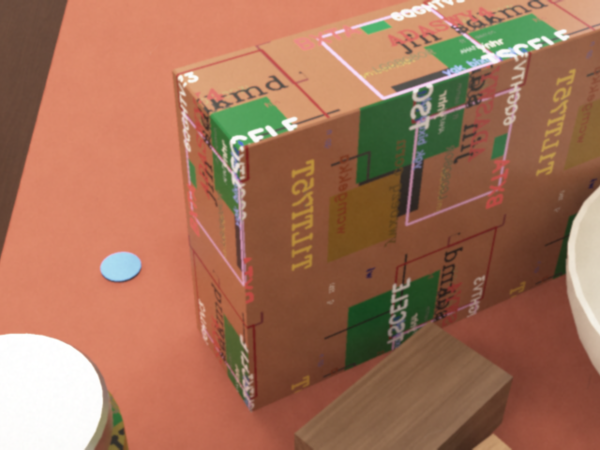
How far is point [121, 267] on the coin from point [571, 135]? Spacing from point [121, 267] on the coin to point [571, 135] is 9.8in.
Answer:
9.8in.
